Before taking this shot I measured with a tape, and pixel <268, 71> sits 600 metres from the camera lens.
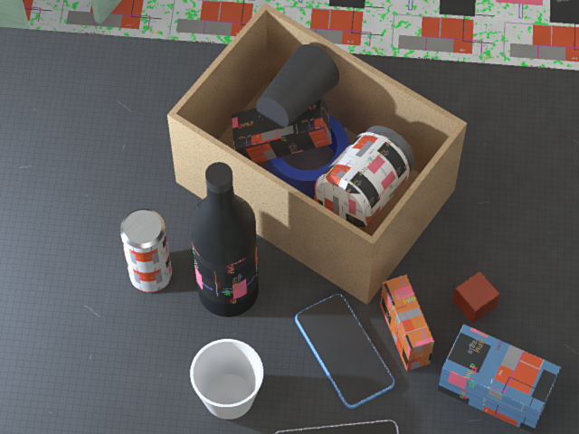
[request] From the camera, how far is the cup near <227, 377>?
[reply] Roughly 1.99 metres.
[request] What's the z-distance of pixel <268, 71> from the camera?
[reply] That 600 metres doesn't fit this picture. I'd estimate 2.17 metres.
